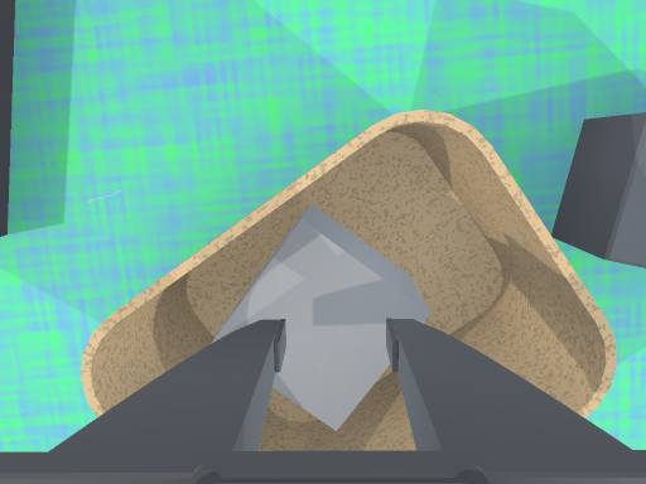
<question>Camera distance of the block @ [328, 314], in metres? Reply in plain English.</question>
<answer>The distance between the lens and the block @ [328, 314] is 0.17 meters.</answer>
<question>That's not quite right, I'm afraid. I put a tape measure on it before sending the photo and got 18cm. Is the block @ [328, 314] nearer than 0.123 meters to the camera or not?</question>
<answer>No.</answer>
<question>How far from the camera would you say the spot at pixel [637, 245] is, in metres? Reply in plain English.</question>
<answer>The distance from the camera to the spot at pixel [637, 245] is 0.179 meters.</answer>
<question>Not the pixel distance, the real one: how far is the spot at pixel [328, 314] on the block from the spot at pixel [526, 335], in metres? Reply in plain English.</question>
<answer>A straight line from the spot at pixel [328, 314] on the block to the spot at pixel [526, 335] would be 0.07 meters long.</answer>
